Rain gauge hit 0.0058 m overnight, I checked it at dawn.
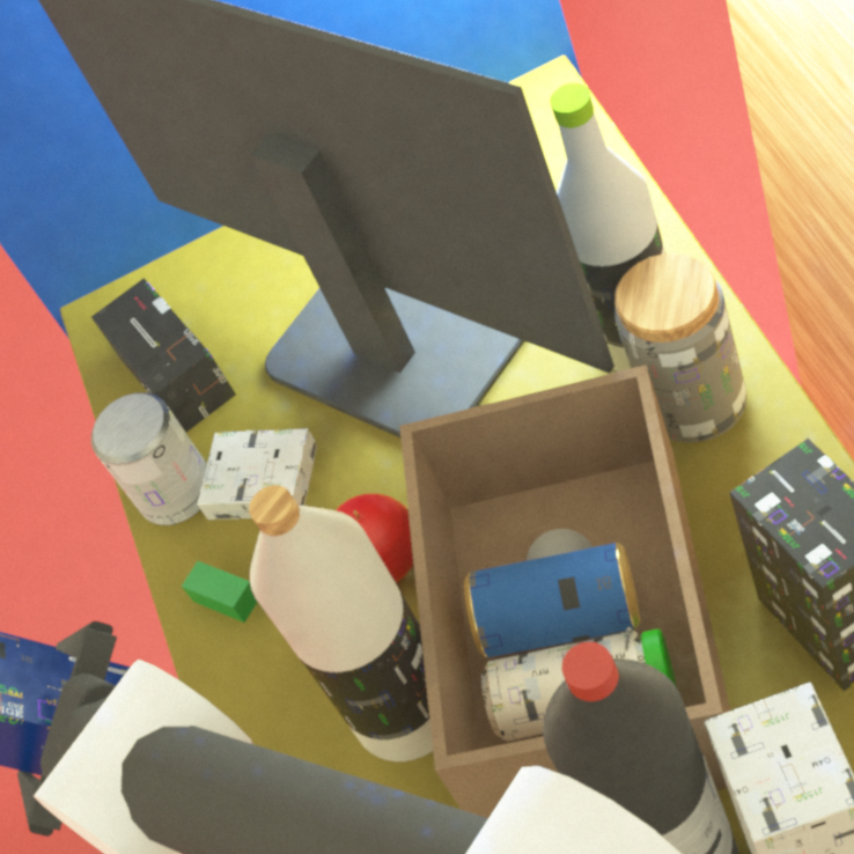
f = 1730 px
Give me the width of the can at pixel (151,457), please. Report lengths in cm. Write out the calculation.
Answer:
Distance ≈ 150.2 cm
Endpoints: (119, 484), (186, 434)
Size in pixels = sqrt((186 - 119)^2 + (484 - 434)^2) = 84 px
Physical size = distance * size in pixels / focal length = 150.2 * 84 / 1730 = 7.3 cm
